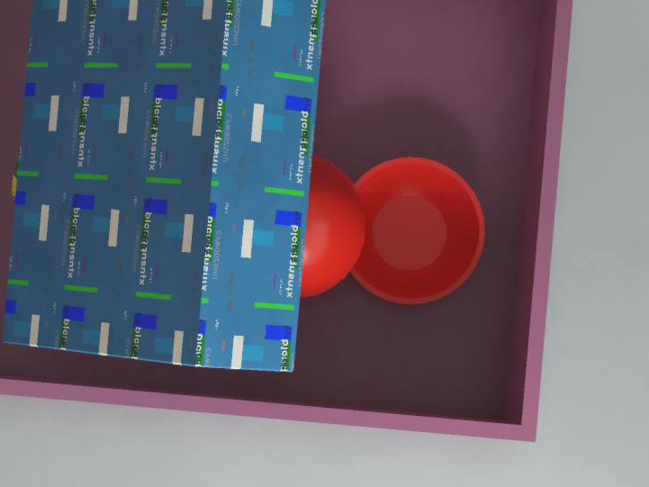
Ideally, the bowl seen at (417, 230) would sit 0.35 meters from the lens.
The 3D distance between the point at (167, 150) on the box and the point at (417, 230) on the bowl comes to 0.24 meters.
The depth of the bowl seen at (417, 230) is 1.55 meters.
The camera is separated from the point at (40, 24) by 1.43 meters.
